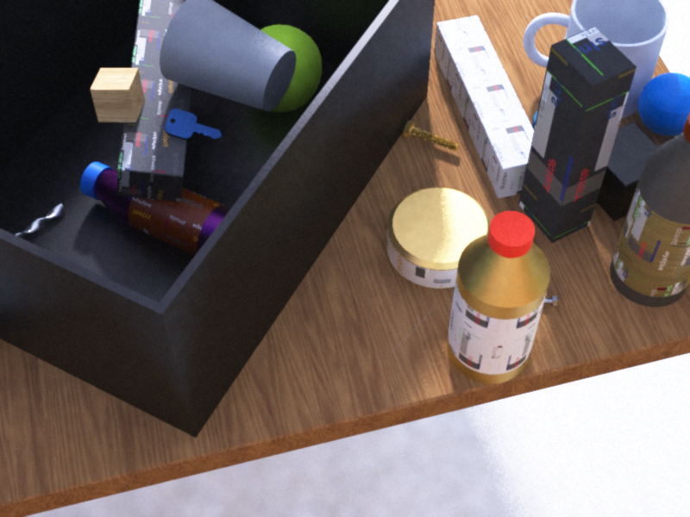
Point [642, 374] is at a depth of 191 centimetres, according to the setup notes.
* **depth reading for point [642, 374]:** 191 centimetres
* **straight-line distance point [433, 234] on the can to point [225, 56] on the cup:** 23 centimetres
